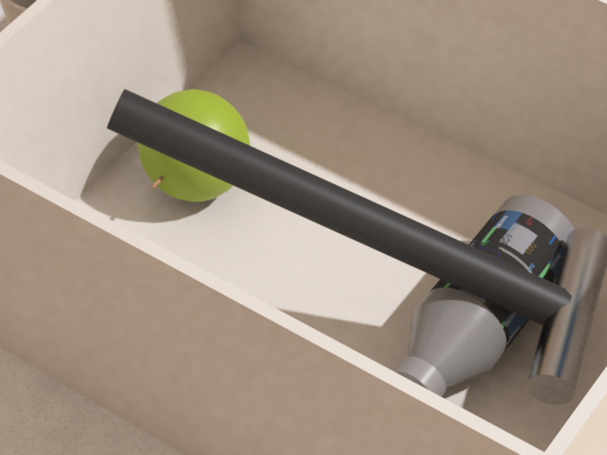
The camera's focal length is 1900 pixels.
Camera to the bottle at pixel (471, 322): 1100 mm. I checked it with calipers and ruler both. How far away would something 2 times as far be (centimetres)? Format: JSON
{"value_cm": 220}
